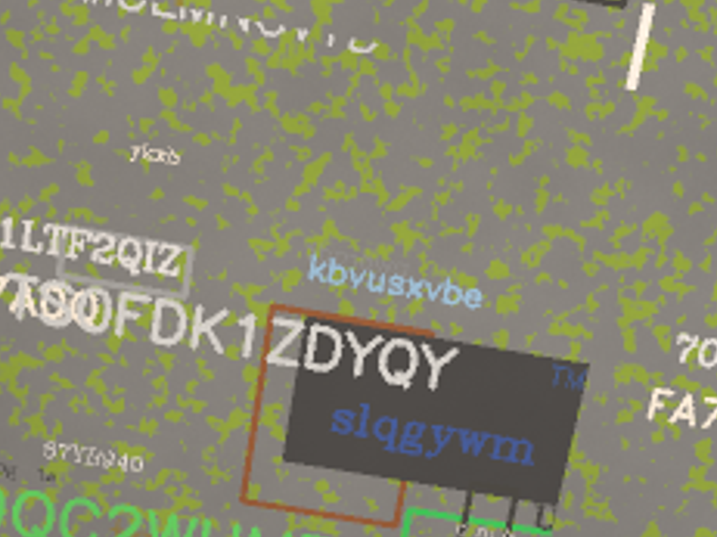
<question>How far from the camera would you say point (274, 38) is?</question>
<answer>26.2 centimetres</answer>
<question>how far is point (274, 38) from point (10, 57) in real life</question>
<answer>6.5 centimetres</answer>
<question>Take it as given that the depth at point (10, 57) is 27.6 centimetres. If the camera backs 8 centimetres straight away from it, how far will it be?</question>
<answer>35.6 centimetres</answer>
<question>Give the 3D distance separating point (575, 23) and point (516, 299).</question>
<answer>7.4 centimetres</answer>
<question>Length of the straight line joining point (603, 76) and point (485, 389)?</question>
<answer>9 centimetres</answer>
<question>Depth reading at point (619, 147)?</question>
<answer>27.7 centimetres</answer>
